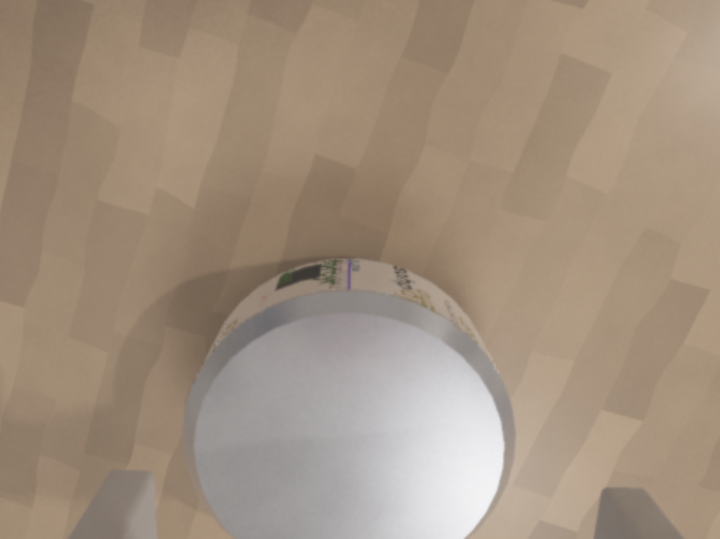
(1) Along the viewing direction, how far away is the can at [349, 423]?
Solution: 147 millimetres
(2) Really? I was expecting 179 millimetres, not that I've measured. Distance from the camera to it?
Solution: 147 millimetres
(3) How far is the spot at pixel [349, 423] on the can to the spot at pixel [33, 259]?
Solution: 103 millimetres
